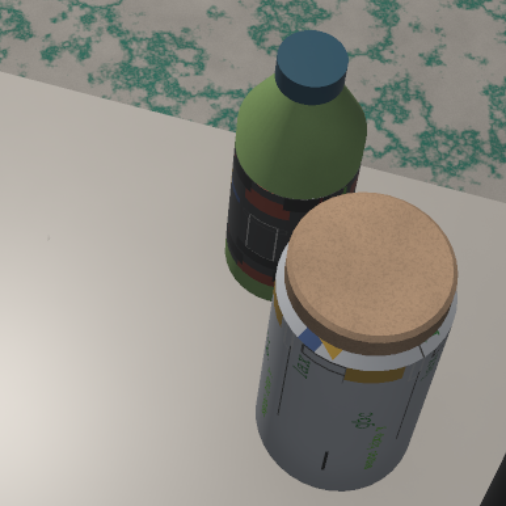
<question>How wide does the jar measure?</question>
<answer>Roughly 69 millimetres.</answer>
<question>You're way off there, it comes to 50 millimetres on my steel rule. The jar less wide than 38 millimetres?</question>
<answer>No.</answer>
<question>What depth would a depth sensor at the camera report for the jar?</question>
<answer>Roughly 414 millimetres.</answer>
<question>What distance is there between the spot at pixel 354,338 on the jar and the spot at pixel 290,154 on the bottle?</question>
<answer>Roughly 75 millimetres.</answer>
